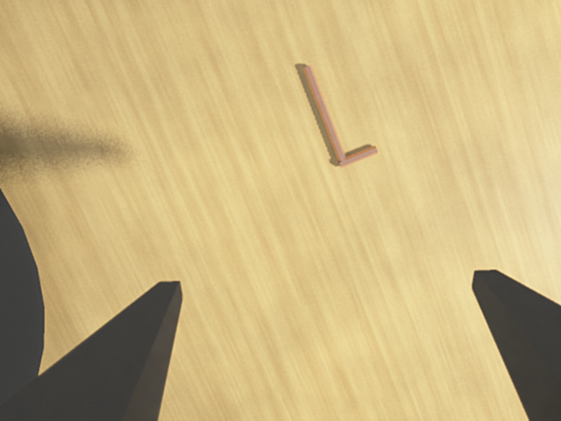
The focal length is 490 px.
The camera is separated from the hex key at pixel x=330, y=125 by 23.5 cm.
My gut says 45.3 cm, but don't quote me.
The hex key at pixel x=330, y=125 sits 23.5 cm from the camera.
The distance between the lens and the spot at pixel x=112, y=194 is 24.2 cm.
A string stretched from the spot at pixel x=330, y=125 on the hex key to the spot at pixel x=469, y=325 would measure 13 cm.
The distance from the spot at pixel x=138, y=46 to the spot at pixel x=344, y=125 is 10.4 cm.
